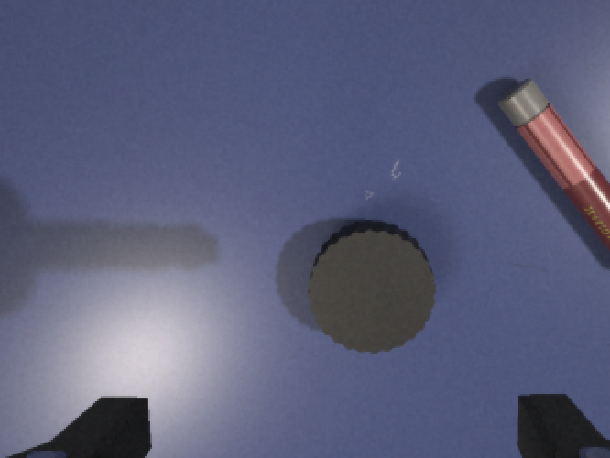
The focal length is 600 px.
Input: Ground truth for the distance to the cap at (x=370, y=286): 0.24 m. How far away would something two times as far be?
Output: That would be 0.48 m.
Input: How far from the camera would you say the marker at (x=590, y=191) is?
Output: The camera sees the marker at (x=590, y=191) at a depth of 0.228 m.
